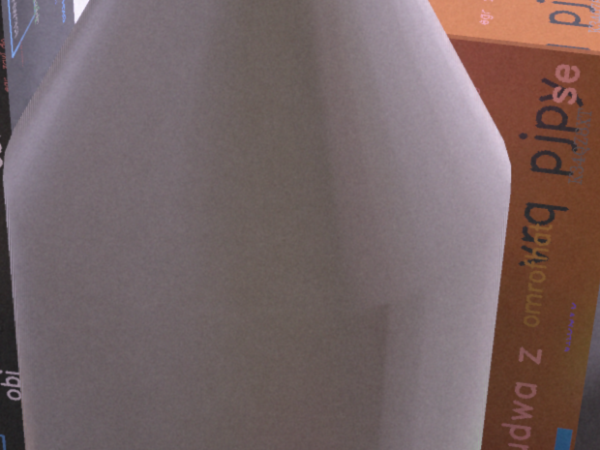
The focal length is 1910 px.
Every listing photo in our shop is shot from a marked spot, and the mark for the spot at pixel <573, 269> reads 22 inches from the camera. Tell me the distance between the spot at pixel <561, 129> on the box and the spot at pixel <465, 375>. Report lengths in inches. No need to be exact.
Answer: 8 inches.
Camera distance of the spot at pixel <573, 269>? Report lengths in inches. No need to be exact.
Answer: 22 inches.
